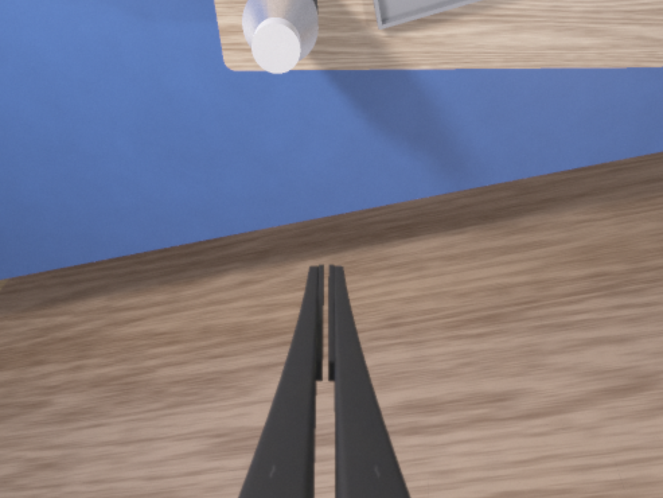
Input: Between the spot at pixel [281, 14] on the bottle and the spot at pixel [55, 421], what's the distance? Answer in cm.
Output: 68.9 cm
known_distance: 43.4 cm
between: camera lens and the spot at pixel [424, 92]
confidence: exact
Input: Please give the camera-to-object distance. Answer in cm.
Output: 43.4 cm
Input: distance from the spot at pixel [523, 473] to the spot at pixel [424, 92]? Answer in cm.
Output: 42.5 cm
